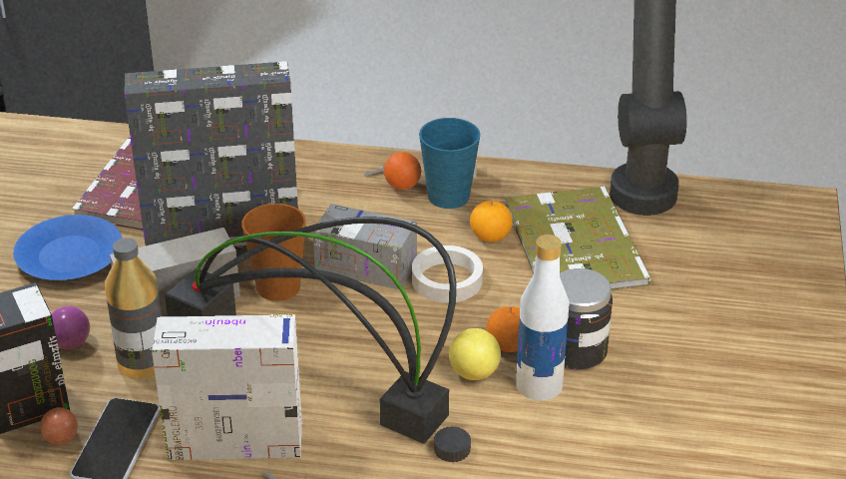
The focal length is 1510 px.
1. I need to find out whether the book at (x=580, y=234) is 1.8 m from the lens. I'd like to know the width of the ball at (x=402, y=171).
0.05 m
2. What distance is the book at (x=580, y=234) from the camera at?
2.18 m
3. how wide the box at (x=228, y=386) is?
0.17 m
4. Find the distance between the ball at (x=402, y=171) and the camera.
2.25 m
